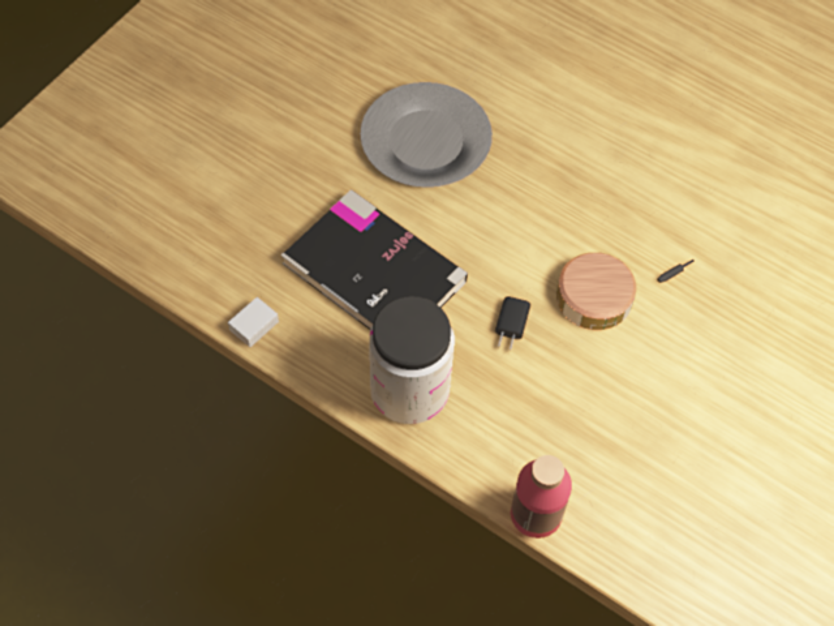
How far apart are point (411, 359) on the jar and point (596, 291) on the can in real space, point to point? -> 0.9 feet.
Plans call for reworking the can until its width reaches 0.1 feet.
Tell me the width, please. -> 0.3 feet.
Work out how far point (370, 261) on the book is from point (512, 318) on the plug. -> 0.6 feet.
